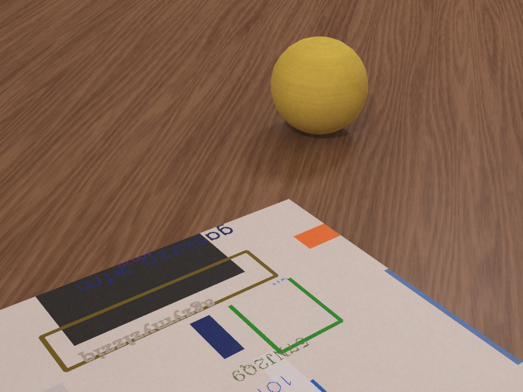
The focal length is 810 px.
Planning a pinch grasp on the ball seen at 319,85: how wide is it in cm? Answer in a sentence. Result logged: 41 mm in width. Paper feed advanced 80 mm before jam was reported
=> The answer is 4.1 cm.
